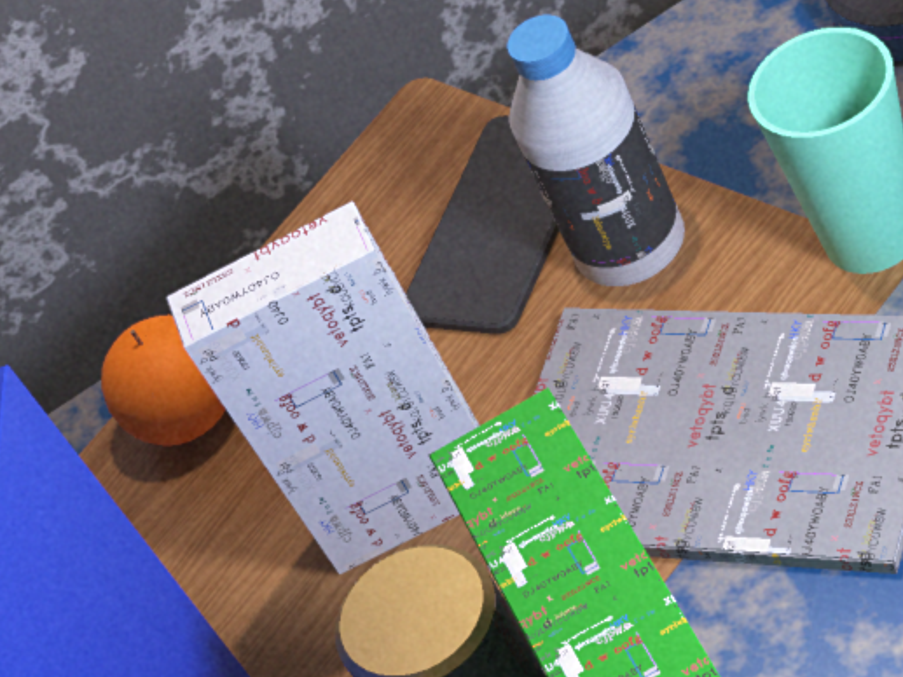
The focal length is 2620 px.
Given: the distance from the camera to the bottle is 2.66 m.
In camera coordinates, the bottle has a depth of 2.66 m.
